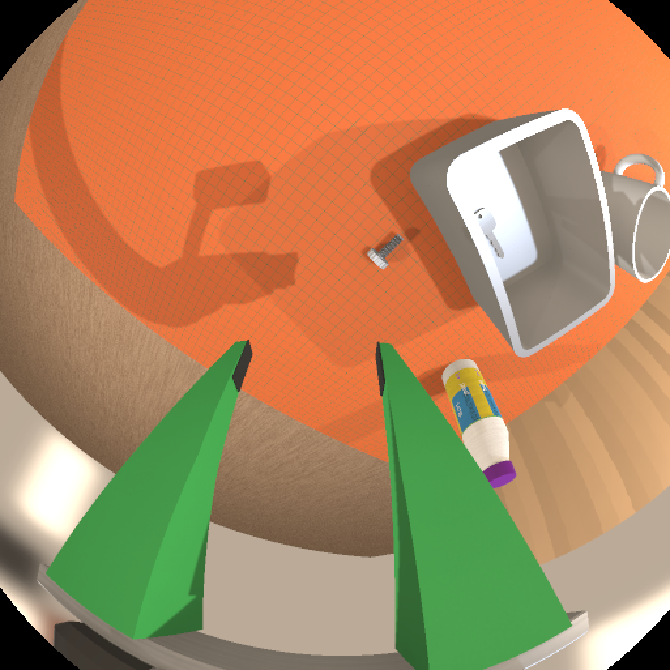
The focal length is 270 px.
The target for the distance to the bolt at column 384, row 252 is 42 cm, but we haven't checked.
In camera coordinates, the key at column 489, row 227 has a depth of 18.4 cm.
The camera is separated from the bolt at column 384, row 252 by 19.9 cm.
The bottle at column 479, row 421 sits 20.6 cm from the camera.
